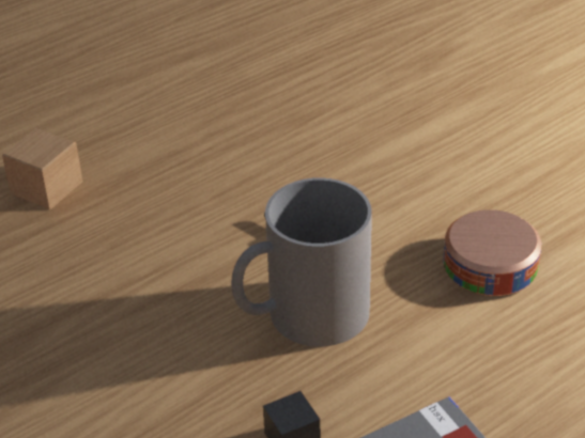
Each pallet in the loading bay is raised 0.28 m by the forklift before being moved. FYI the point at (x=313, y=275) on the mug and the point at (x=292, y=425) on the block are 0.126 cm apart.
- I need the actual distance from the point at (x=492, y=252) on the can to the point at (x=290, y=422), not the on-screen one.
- 0.258 m
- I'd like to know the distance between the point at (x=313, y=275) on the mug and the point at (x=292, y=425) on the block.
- About 0.126 m, going by the photo. Is 0.126 cm a typo?
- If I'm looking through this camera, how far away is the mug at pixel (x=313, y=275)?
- 1.008 m
